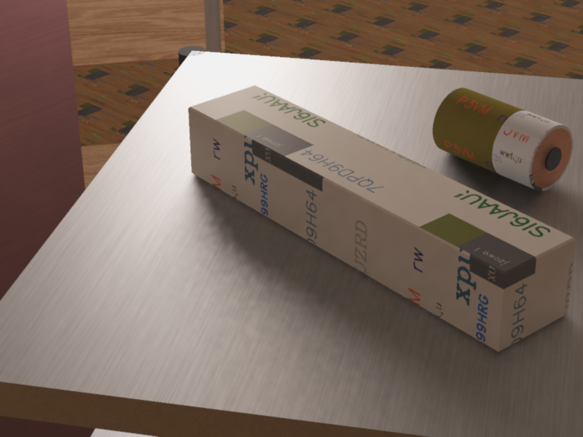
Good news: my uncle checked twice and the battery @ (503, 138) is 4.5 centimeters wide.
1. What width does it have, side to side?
4.5 centimeters.
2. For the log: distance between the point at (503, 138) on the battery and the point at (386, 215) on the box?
15.3 centimeters.
